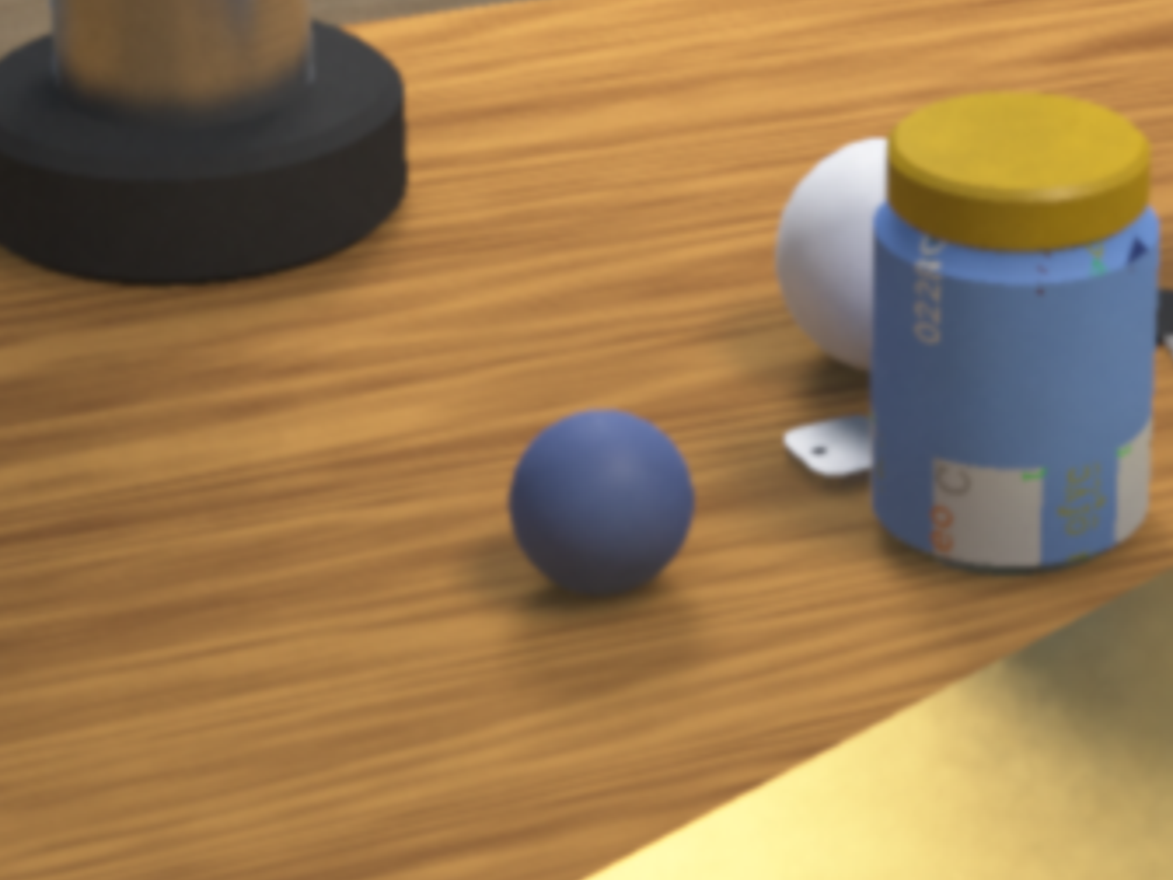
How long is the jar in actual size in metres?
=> ~0.106 metres
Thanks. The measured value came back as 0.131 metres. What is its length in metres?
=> 0.131 metres
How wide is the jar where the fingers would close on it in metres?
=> ~0.076 metres
